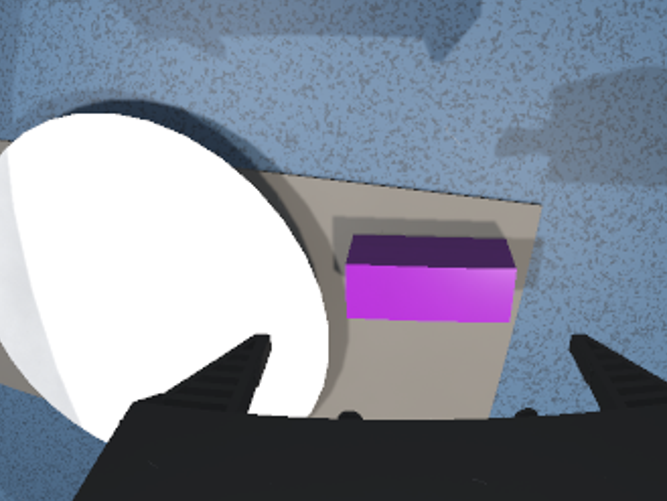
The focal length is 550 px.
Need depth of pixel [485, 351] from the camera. I'd say 34.2 cm.
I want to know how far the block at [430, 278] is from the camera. Estimated at 28.1 cm.
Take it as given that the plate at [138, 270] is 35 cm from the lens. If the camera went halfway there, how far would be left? That comes to 17.5 cm.
